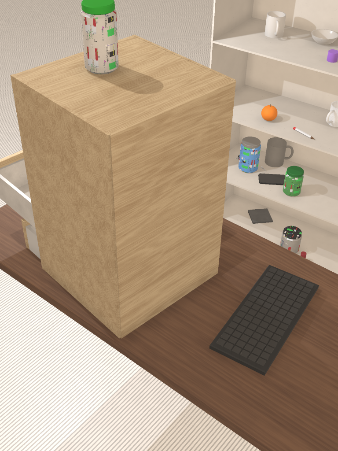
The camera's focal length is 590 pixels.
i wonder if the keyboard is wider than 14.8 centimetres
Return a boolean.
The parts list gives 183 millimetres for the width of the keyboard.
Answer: True.
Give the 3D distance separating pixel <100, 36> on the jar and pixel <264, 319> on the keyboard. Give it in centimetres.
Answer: 95.8 centimetres.
